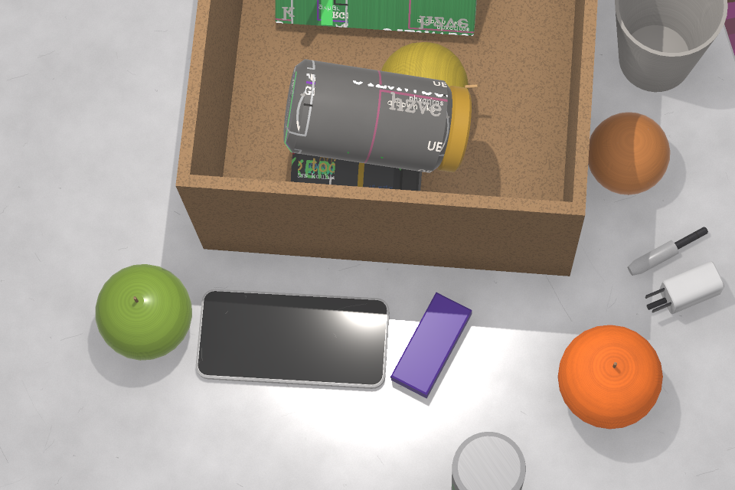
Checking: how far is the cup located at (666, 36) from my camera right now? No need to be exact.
approx. 1.6 m
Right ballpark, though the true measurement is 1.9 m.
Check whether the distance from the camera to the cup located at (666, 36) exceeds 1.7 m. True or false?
true
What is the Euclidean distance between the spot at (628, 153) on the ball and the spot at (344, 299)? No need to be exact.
approx. 0.3 m
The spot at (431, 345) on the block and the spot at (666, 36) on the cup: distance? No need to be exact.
approx. 0.4 m
